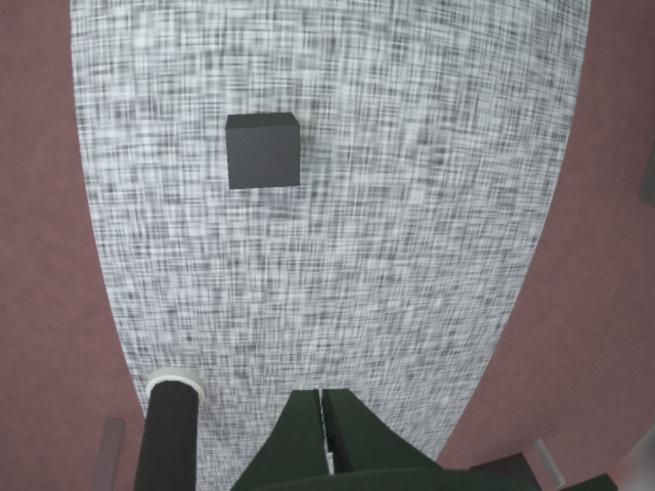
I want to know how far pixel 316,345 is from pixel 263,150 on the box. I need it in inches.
The 3D distance between pixel 263,150 on the box and pixel 316,345 comes to 12.4 in.
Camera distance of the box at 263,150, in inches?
The depth of the box at 263,150 is 13.4 in.
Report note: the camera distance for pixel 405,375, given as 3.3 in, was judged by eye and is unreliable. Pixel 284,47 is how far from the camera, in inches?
Seen from the camera, pixel 284,47 lies at a depth of 14 in.
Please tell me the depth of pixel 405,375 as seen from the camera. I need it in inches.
Along the camera's viewing axis, pixel 405,375 is 24.9 in out.
